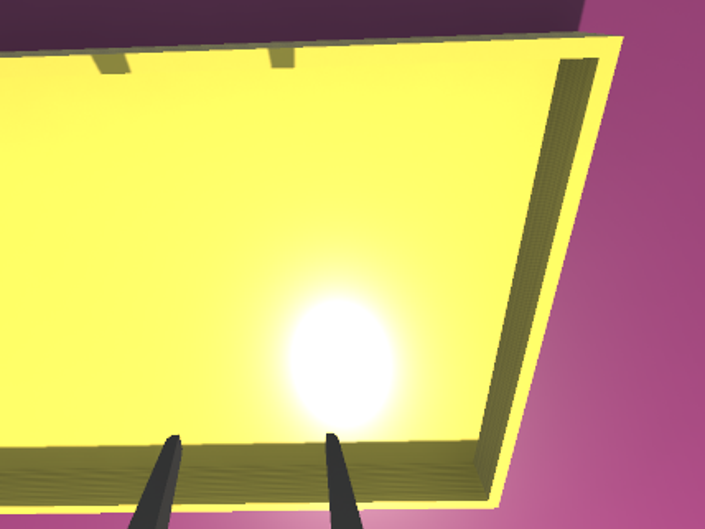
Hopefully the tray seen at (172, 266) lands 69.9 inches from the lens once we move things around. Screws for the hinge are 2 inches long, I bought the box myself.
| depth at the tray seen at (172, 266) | 7.3 inches |
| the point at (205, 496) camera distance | 8.6 inches |
